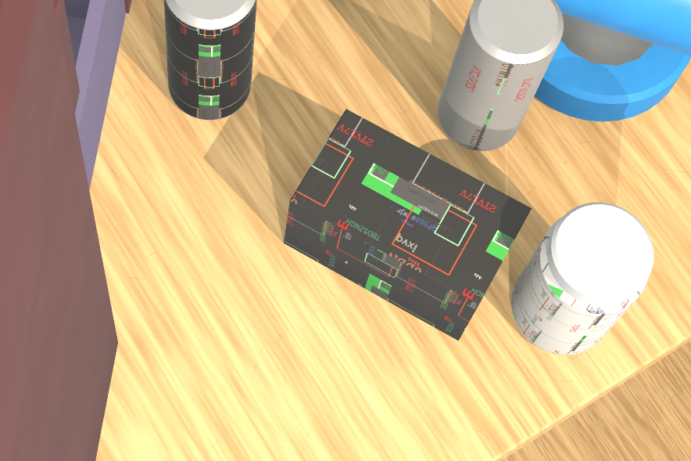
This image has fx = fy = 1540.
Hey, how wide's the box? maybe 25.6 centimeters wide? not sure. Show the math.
Depth ≈ 87.4 cm
Opposite edges: (308, 170), (495, 274)
Size in pixels = √((495 - 308)² + (274 - 170)²) = 214 px
Actual size = depth · size in pixels / focal length = 87.4 · 214 / 1540 = 12.1 cm
